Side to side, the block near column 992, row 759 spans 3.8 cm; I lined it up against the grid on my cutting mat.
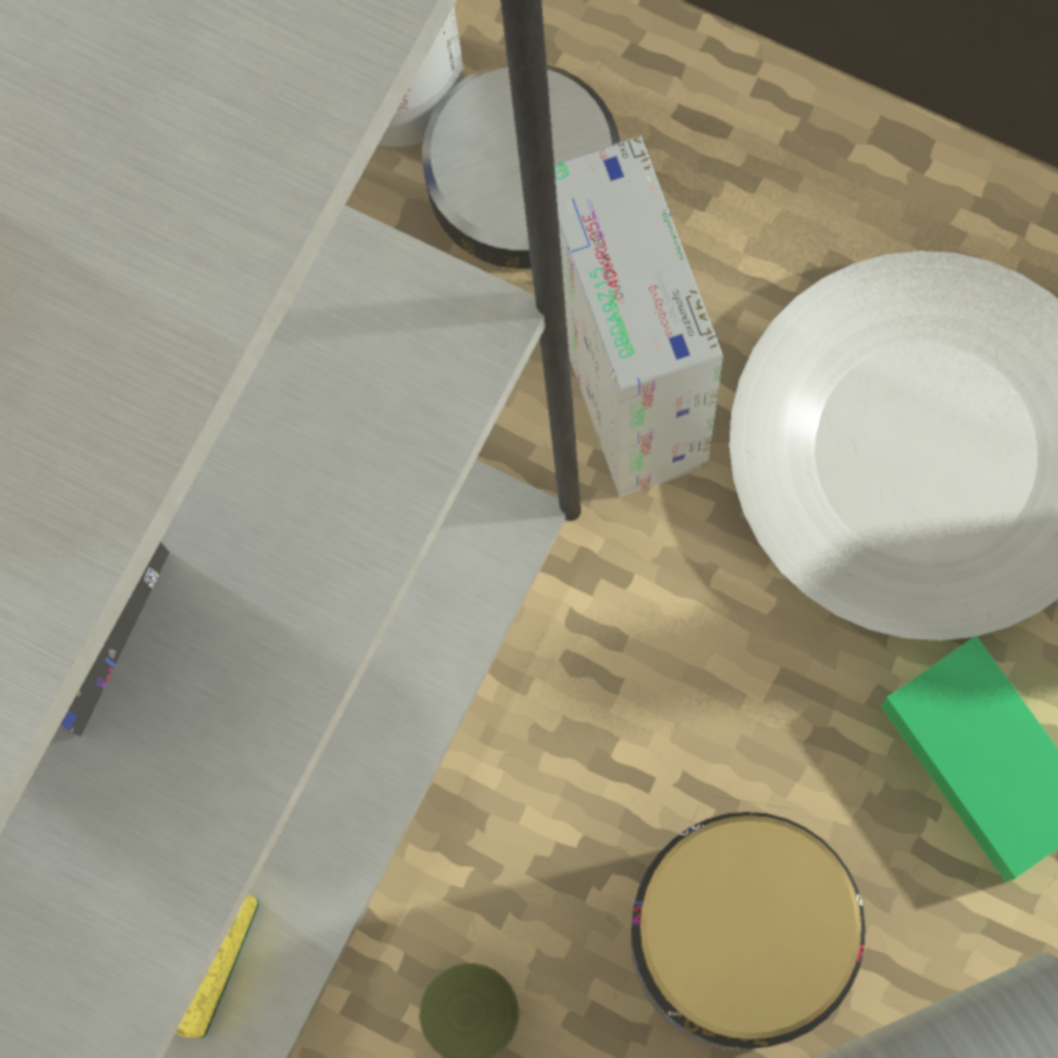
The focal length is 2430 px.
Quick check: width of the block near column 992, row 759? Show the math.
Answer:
Actual size = 3.8 cm (as stated)
There's nothing to calculate: the width is 3.8 cm.
